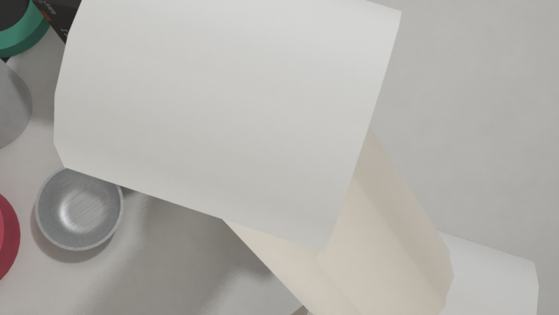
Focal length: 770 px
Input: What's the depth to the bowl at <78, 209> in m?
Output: Around 0.781 m.
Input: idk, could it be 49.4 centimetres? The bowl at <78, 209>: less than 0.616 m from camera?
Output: No
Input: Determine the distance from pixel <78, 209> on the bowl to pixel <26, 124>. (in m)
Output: Looks like 0.106 m.
